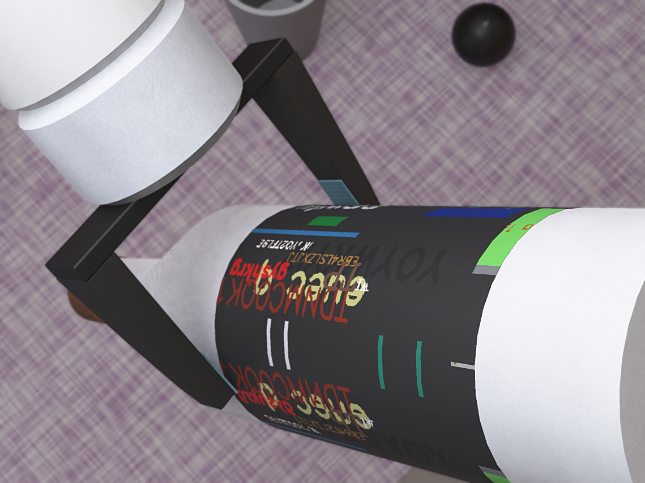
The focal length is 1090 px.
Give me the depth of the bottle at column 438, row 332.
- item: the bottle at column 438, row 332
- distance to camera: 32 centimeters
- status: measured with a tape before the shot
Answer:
32 centimeters
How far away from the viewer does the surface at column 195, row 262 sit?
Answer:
43.2 centimeters
